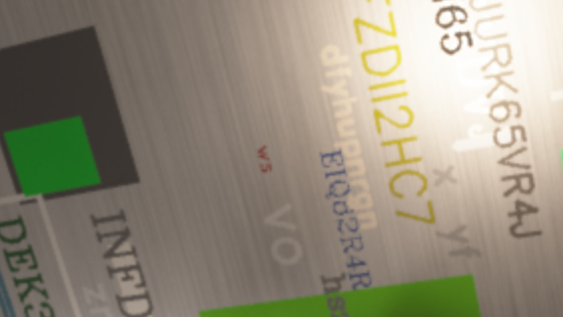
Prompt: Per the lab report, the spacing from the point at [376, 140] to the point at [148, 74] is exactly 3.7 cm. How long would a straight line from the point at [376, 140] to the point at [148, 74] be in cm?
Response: 3.7 cm

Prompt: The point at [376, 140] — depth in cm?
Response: It's 11.6 cm away.

